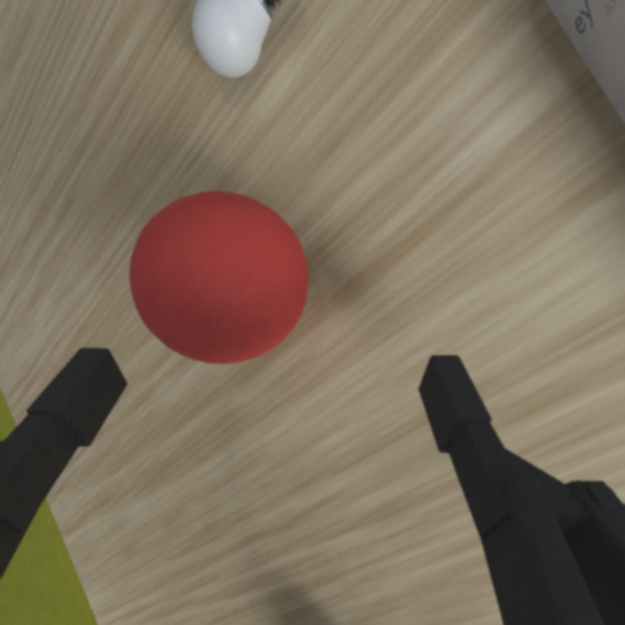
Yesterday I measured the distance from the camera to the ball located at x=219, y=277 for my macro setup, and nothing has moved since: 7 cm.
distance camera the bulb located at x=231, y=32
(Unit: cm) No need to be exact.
10
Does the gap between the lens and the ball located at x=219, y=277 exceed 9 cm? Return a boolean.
False
